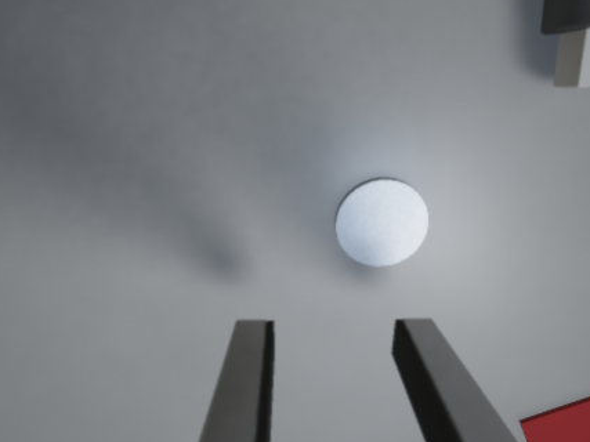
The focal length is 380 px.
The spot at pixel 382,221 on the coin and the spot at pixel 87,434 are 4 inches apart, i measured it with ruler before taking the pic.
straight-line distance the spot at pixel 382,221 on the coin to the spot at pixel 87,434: 4 inches
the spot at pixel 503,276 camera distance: 3 inches
